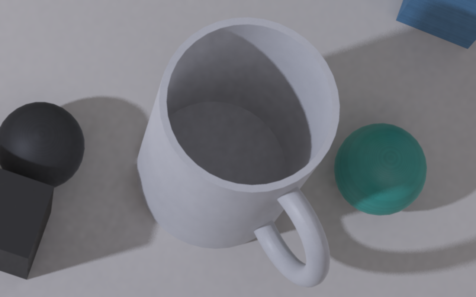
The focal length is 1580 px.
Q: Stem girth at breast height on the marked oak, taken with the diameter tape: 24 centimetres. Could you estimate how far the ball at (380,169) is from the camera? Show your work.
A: True span ≈ 4.2 cm
Opposite edges: (334, 169), (426, 169)
Span in pixels = 426 − 334 = 92 px
Distance from the camera = focal length × true span ÷ span in pixels = 1580 × 4.2 ÷ 92 = 72.1 cm
